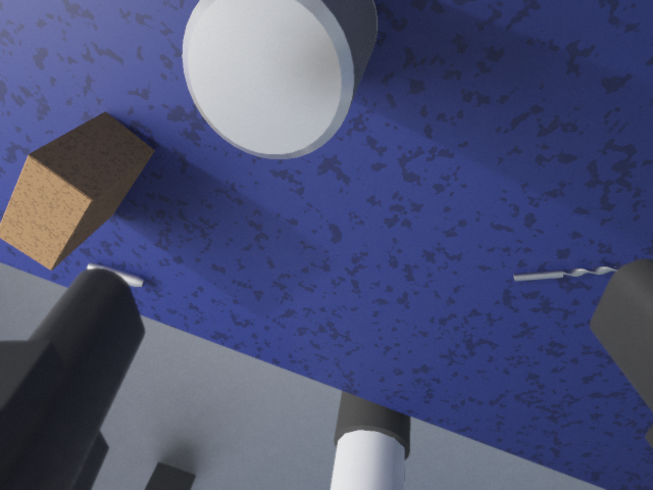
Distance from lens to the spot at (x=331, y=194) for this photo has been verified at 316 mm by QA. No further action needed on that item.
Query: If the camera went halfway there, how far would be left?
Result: 158 mm
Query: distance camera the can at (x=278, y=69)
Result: 149 mm
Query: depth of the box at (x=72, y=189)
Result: 256 mm
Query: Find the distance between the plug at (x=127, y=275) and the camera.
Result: 400 mm
